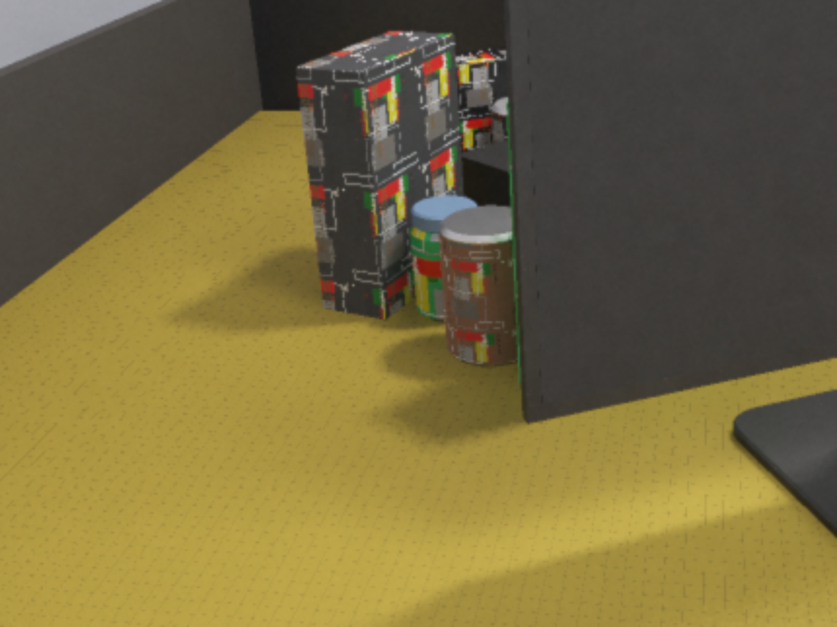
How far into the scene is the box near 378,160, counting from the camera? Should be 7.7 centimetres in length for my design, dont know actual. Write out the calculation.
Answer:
Physical span ~ 24.1 cm
Edges: (374, 37), (391, 314)
Span in the image = sqrt((391 - 374)**2 + (314 - 37)**2) = 278 px
Focal length ~ 1160 px
Depth = focal length * physical span / span in the image = 1160 * 24.1 / 278 = 100.6 cm
